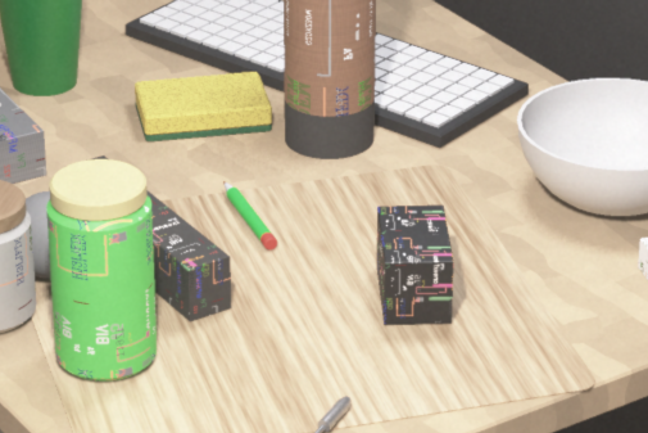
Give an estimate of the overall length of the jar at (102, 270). ~16 centimeters
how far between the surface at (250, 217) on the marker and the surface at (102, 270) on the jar ~26 centimeters
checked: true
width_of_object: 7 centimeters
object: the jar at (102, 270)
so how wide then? 7 centimeters
